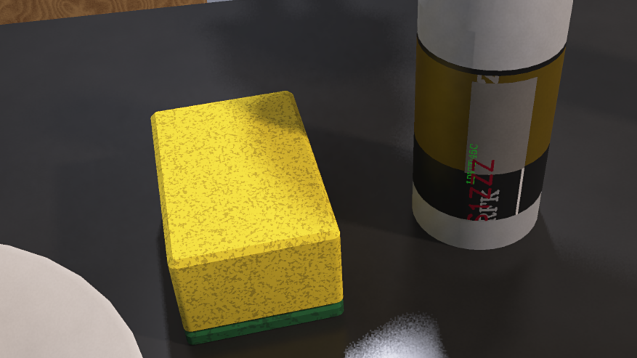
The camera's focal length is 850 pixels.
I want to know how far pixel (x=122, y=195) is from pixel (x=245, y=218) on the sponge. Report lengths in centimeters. My estimate is 9.4 centimetres.
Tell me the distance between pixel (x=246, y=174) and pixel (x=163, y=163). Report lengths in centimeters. approx 3.1 centimetres
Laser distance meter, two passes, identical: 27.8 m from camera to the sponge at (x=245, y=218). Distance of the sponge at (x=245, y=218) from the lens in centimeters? About 27.8 centimetres, going by the photo. Is 27.8 m a typo?
